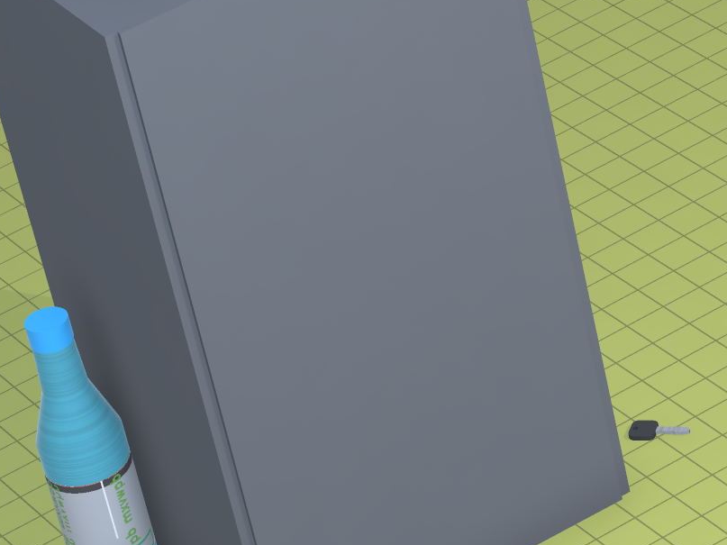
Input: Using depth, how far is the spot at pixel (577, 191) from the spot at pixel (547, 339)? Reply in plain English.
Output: The distance is about 0.45 m.
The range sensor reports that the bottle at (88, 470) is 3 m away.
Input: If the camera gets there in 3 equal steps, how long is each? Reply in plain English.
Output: That comes to 1 m.
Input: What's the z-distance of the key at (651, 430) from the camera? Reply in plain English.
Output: 3.12 m.
